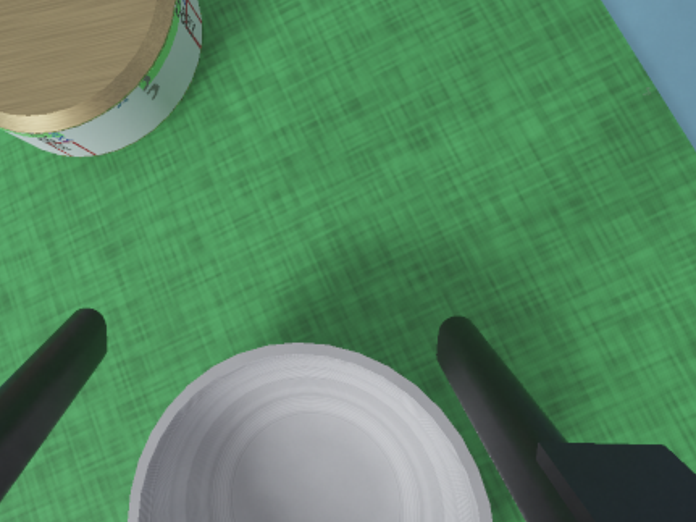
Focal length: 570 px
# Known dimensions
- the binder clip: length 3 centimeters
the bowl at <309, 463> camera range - 18 centimeters
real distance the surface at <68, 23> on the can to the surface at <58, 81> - 2 centimeters
